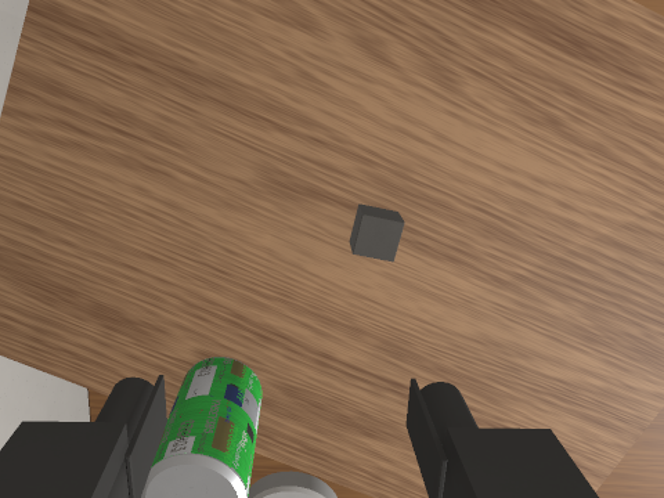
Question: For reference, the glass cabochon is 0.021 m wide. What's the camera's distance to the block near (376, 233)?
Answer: 0.366 m

